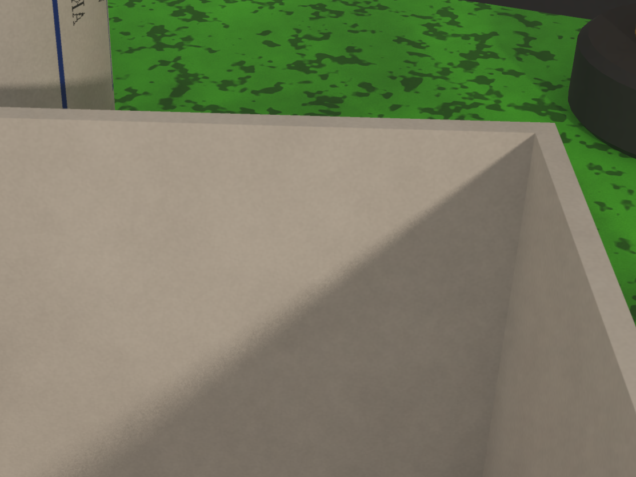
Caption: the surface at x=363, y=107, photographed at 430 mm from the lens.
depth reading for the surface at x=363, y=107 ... 430 mm.
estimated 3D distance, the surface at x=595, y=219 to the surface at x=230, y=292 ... 192 mm.
